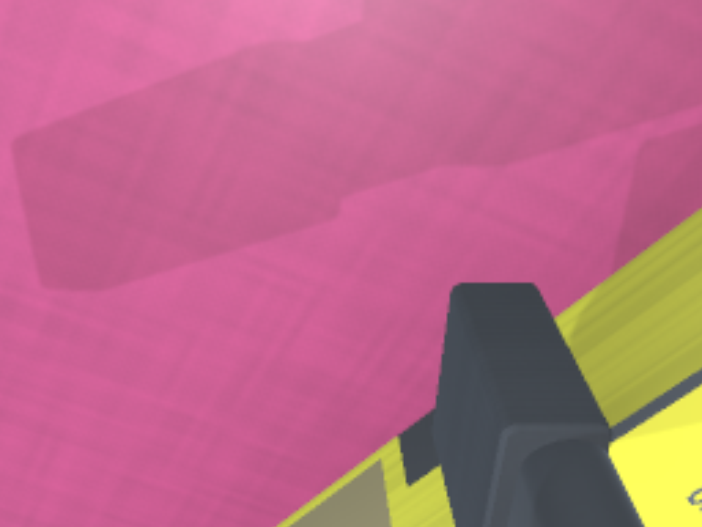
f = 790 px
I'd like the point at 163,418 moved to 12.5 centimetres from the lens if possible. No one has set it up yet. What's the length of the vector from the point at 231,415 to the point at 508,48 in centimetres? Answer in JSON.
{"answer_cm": 7.7}
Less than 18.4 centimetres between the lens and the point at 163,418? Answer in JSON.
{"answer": true}
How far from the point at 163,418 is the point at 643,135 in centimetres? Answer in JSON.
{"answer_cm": 9}
